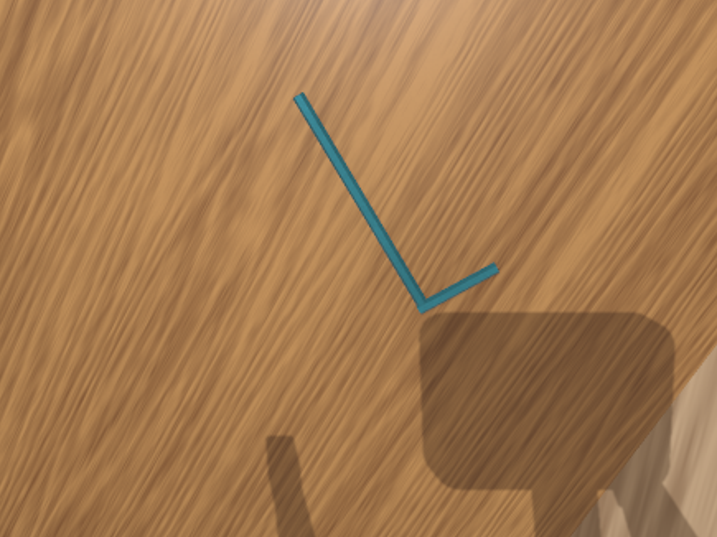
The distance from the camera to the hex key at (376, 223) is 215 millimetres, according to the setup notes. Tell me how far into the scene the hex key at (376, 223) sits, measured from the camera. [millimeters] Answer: The hex key at (376, 223) has a depth from the camera of 215 millimetres.
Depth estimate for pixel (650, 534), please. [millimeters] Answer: Measured from the camera, pixel (650, 534) is 236 millimetres away.
